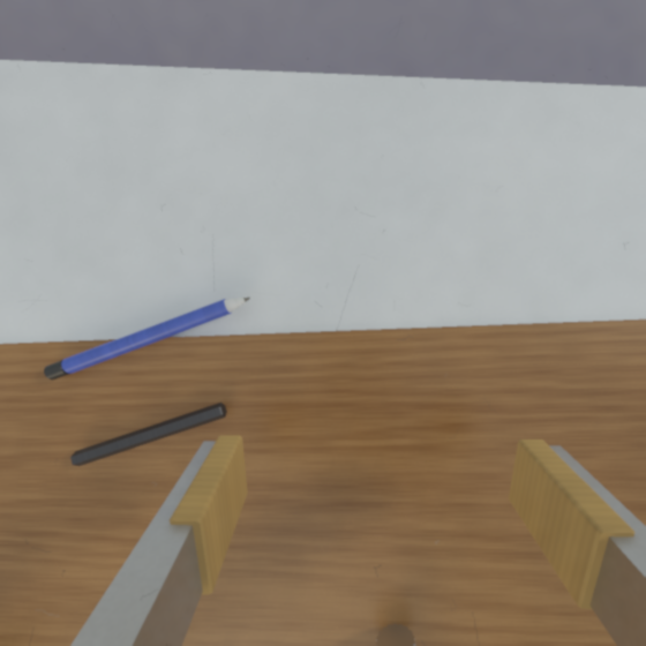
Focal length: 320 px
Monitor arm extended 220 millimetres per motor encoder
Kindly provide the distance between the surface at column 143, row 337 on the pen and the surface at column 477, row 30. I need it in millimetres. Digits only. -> 492
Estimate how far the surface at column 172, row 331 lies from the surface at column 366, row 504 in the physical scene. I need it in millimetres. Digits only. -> 108
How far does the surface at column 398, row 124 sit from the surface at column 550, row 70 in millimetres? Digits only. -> 441
